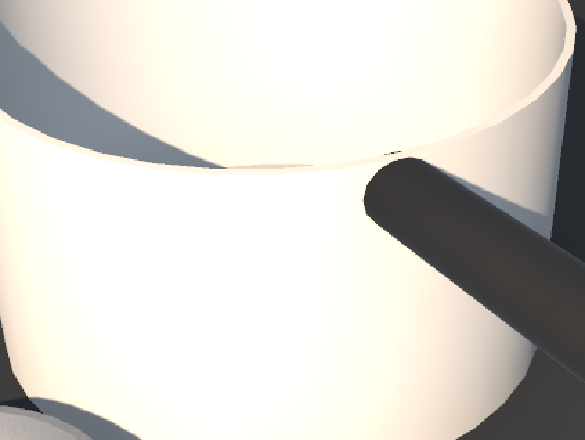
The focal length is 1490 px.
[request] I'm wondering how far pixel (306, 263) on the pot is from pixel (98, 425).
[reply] approx. 100 mm
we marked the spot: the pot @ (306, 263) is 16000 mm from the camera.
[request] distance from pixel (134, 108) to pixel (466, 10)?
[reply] approx. 137 mm
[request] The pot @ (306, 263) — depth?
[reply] Roughly 417 mm. The 16000 mm figure must have the wrong number or unit.
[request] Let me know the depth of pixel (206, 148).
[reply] approx. 614 mm
